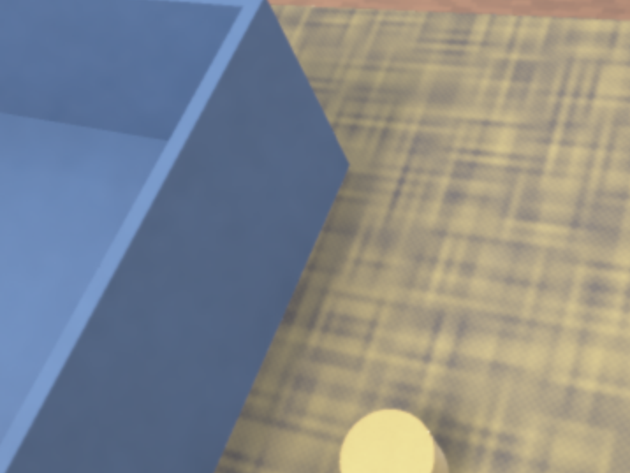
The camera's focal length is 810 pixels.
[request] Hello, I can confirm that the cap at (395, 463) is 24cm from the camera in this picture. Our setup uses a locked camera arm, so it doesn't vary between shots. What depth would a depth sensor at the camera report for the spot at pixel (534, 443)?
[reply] The depth is 25.2cm.
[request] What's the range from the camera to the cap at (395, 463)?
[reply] The answer is 24cm.
